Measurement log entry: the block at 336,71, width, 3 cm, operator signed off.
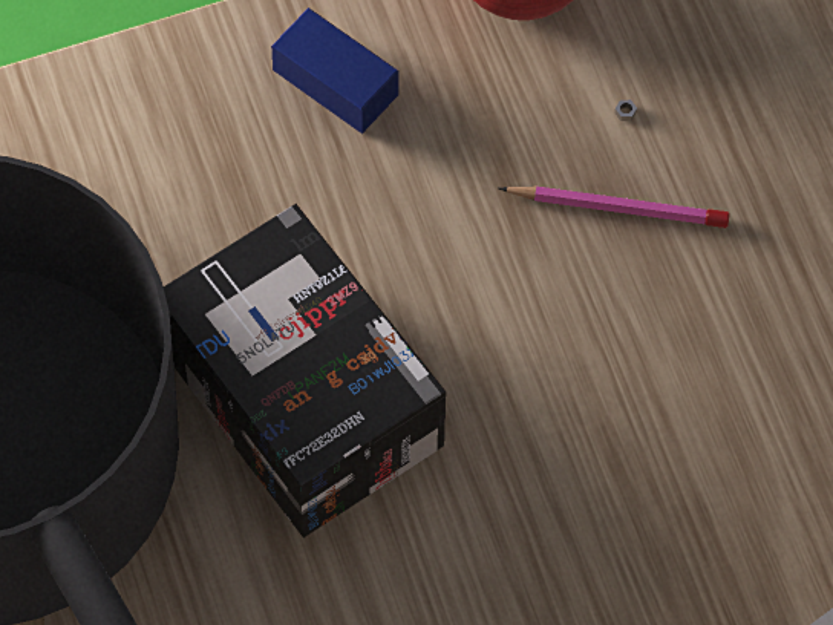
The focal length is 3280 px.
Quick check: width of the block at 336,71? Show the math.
Actual size ≈ 3.0 cm (your figure)
No estimate is needed, so the answer is 3.0 cm.
